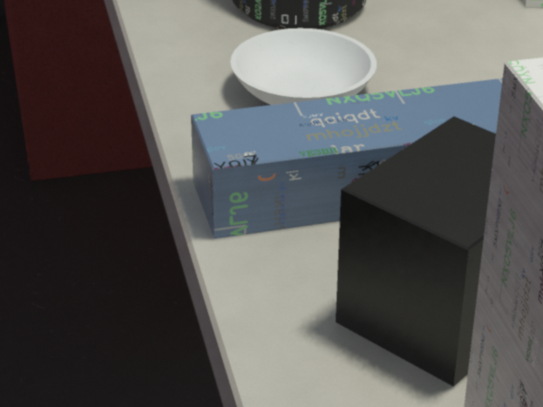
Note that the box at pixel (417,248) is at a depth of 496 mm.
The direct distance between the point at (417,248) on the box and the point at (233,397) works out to 95 mm.
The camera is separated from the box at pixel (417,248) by 496 mm.
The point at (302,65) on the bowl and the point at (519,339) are 340 mm apart.
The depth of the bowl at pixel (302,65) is 728 mm.
